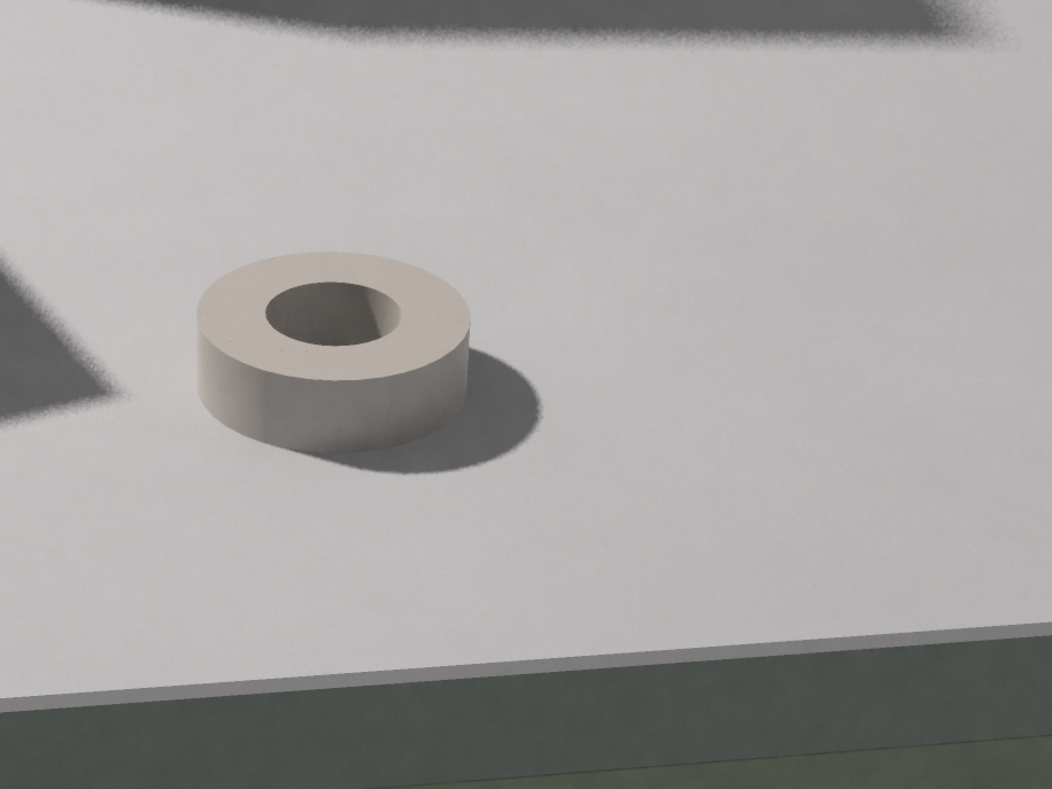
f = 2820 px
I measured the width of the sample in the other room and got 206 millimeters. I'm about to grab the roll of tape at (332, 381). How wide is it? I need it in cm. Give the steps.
Depth: about 65.0 cm
Edges: (196, 352), (468, 352)
Size in the image = 468 - 196 = 272 px
True size = depth * size in the image / focal length = 65.0 * 272 / 2820 = 6.3 cm
